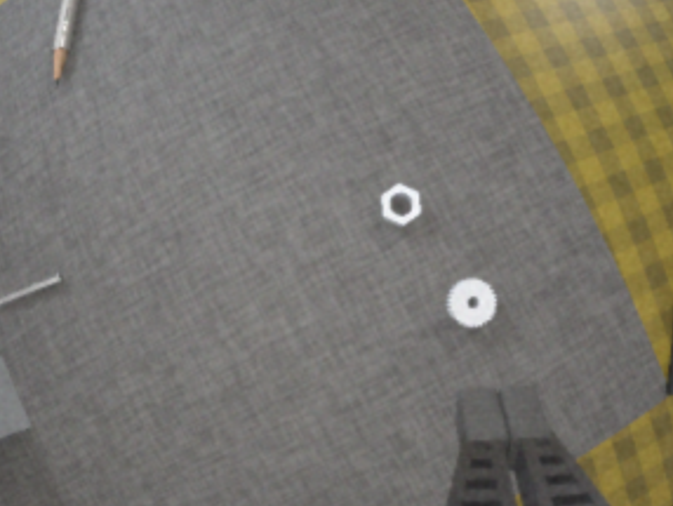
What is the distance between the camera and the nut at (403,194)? 225 millimeters
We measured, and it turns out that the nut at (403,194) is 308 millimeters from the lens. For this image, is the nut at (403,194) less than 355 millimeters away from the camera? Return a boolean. True
